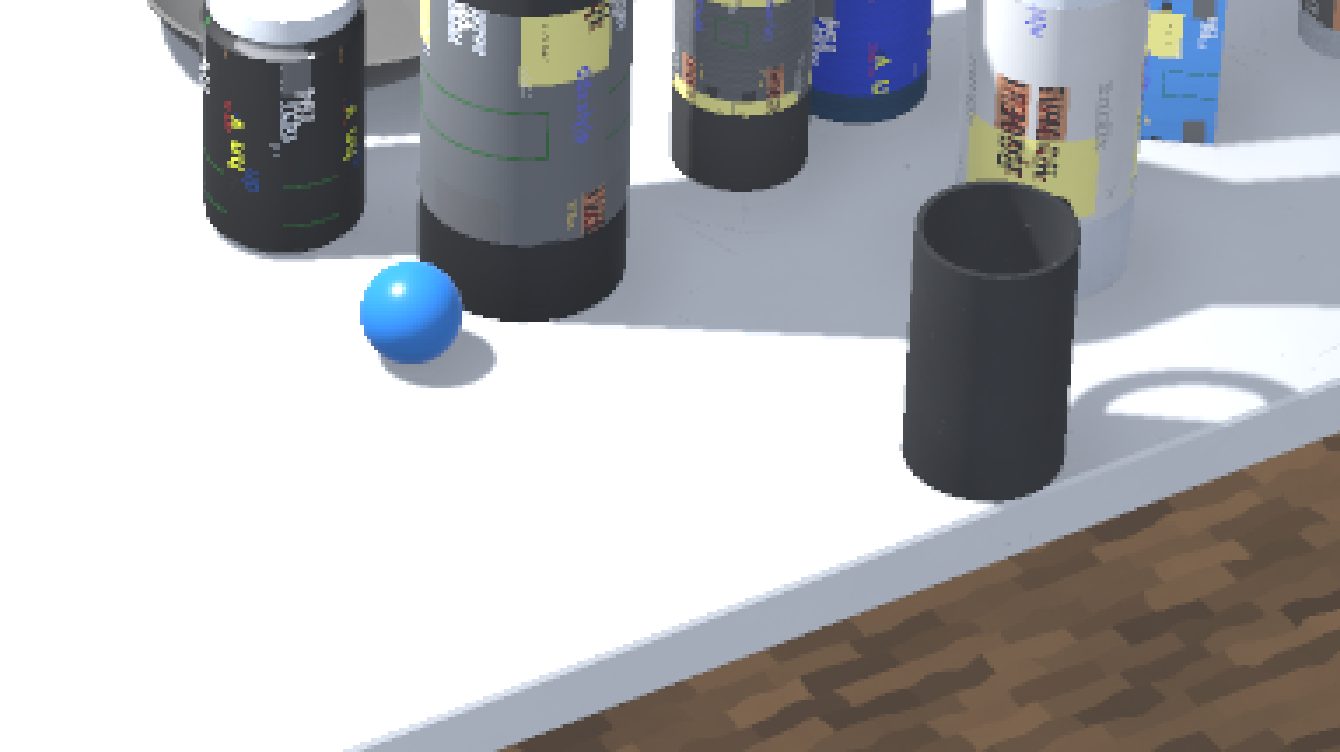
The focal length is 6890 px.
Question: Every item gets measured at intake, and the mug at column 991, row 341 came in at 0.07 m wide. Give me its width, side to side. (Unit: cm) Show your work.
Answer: Physical size ≈ 7.0 cm, as given
Answer: 7.0 cm
